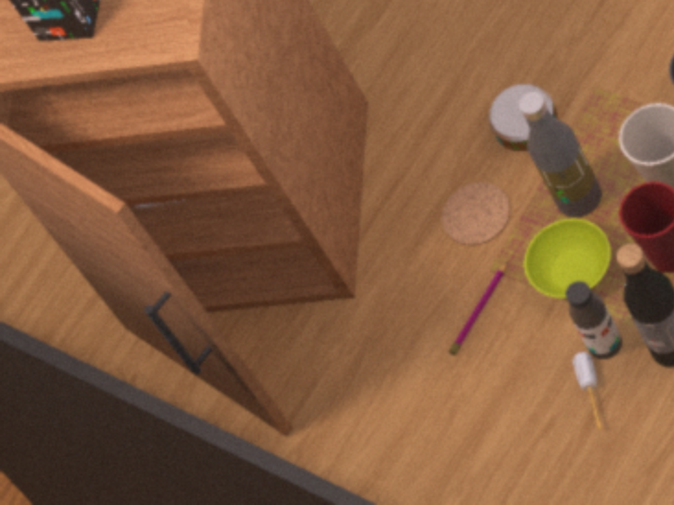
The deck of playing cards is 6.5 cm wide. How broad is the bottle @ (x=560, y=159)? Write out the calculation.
Depth ≈ 387.8 cm
Edges: (537, 163), (576, 143)
Apparent size = √((576 − 537)² + (163 − 143)²) = 44 px
Focal length ≈ 3200 px
True size = depth × apparent size / focal length = 387.8 × 44 / 3200 = 5.3 cm
